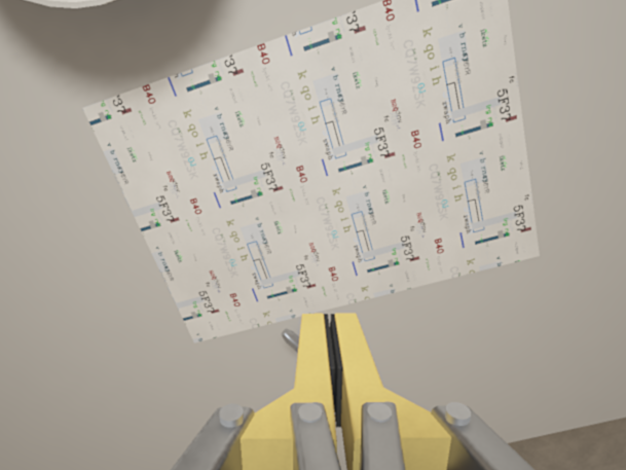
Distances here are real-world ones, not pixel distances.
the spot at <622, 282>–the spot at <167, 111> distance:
15in
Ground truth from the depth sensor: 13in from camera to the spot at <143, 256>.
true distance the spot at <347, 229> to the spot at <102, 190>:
7in
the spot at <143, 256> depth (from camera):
13in
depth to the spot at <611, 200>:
12in
